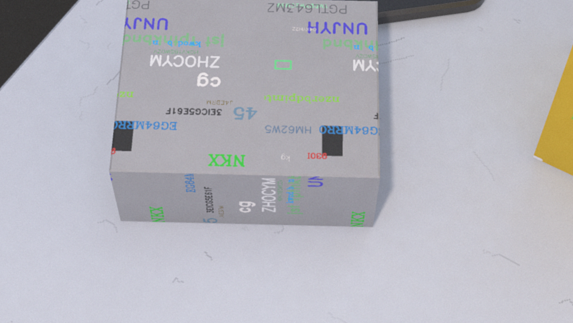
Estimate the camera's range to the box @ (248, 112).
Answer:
48.8 cm
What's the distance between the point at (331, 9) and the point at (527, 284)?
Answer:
13.6 cm
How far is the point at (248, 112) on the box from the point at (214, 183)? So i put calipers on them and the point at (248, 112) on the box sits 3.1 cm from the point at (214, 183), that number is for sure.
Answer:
3.1 cm
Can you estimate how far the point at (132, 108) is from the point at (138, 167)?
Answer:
2.7 cm
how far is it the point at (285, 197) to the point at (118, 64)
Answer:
11 cm
